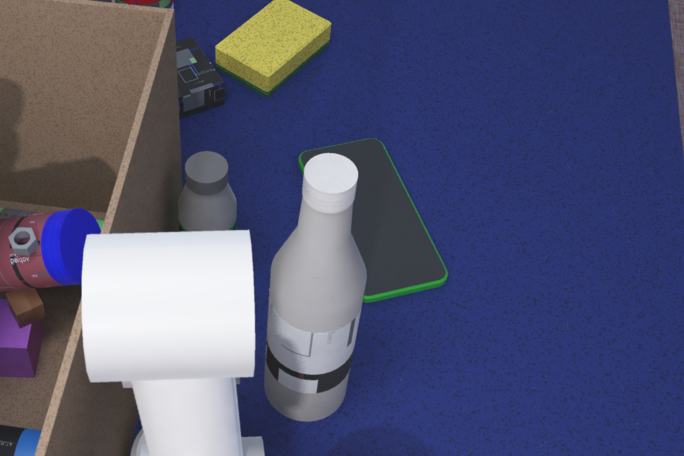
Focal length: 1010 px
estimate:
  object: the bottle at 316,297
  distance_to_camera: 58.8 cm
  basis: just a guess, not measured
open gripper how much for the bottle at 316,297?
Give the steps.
Distance from the camera ≈ 62.2 cm
Edge pixels: (269, 284), (364, 290)
Apparent size = √((364 - 269)² + (290 - 284)²) = 95 px
Physical size = distance from the camera × apparent size / focal length = 62.2 × 95 / 1010 = 5.9 cm
